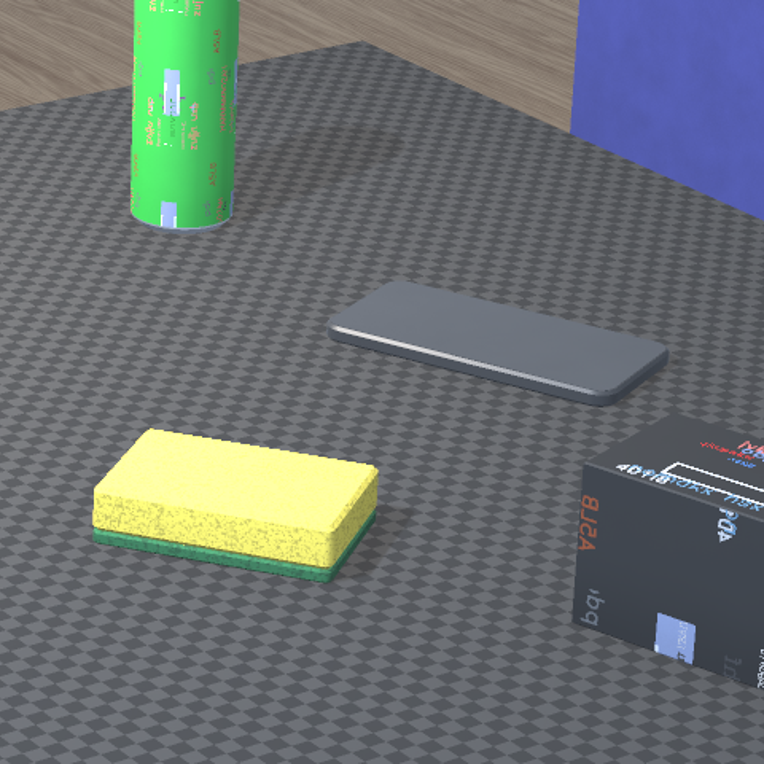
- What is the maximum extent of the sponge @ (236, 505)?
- Roughly 0.12 metres
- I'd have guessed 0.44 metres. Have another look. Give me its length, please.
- Roughly 0.12 metres
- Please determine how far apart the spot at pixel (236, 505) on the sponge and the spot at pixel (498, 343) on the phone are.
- Roughly 0.26 metres
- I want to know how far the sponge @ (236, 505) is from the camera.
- Roughly 1.59 metres
